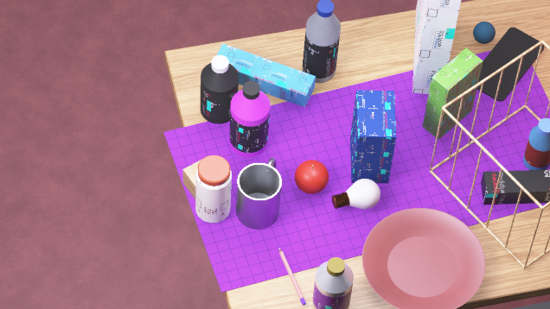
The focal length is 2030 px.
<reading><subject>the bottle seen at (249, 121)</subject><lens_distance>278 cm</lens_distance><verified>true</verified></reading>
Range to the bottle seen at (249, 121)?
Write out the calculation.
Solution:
Depth ≈ 278.0 cm, as given
There's nothing to calculate: the depth is 278.0 cm.
